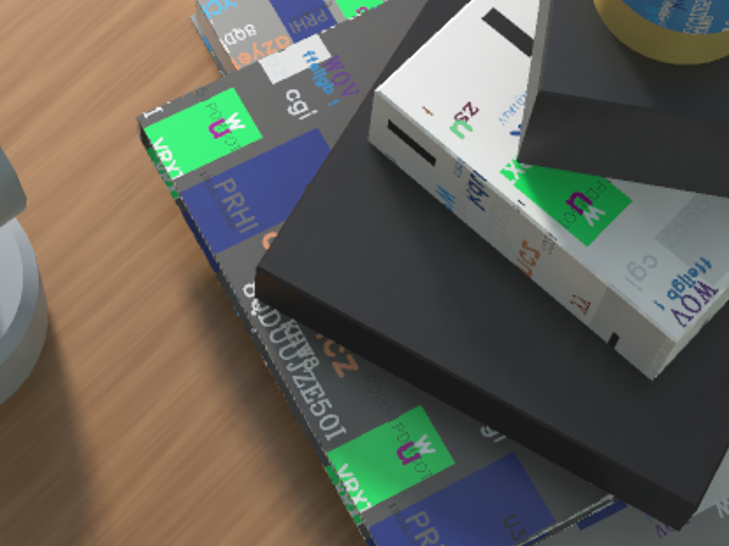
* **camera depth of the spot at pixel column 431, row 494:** 0.506 m
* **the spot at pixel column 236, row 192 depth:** 0.537 m
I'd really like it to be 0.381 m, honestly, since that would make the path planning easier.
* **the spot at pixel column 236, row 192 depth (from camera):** 0.537 m
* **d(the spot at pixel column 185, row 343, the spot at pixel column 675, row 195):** 0.16 m
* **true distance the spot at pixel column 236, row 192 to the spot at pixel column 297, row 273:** 0.046 m
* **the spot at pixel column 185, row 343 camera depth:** 0.558 m
